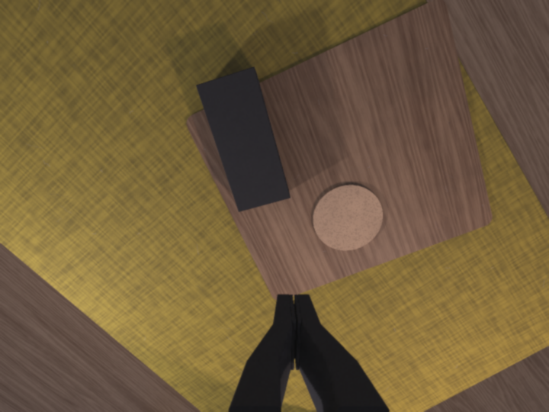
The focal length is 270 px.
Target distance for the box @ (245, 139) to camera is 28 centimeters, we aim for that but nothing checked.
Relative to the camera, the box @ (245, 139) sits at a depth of 31 centimeters.
